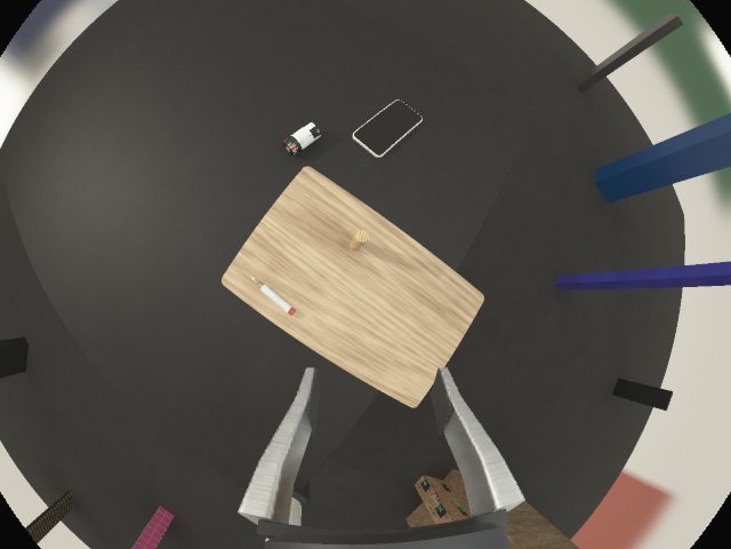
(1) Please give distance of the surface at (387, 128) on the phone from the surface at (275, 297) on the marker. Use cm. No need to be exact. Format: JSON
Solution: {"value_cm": 37}
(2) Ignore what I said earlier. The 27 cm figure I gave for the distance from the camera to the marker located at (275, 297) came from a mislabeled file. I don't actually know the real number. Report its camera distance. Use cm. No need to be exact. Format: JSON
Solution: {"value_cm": 40}
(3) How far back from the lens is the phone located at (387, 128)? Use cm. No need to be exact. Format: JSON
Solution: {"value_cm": 45}
